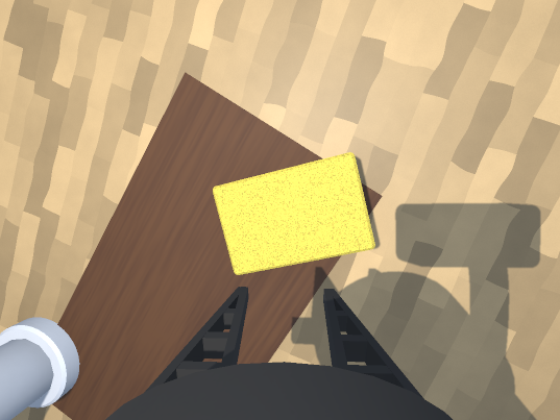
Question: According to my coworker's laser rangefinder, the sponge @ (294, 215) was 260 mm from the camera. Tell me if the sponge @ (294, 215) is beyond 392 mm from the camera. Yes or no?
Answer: No.

